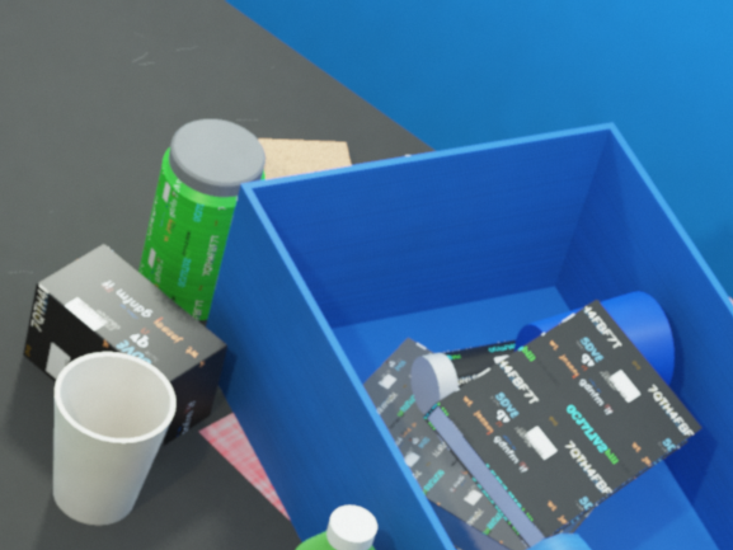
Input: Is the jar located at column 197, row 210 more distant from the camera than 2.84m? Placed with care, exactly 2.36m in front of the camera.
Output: No.
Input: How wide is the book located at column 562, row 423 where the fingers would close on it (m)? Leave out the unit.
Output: 0.12
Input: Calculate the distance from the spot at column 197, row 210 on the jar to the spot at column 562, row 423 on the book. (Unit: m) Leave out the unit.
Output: 0.31
